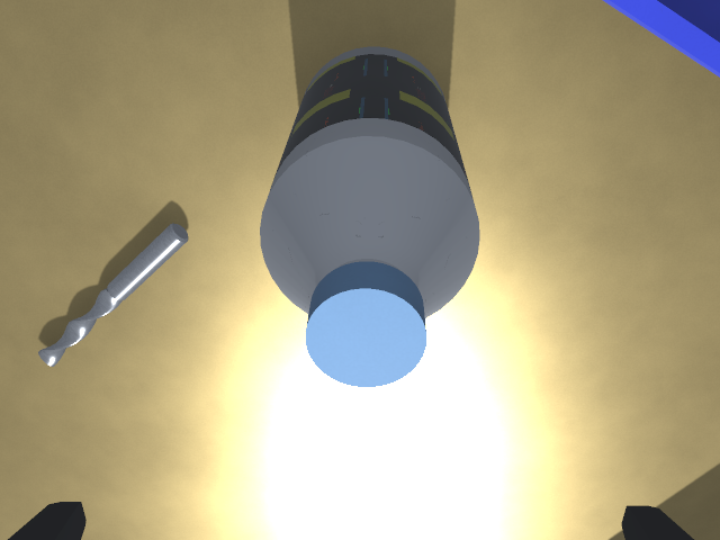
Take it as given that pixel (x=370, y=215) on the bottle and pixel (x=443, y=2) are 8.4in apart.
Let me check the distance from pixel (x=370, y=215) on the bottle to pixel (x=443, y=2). 8.4in.
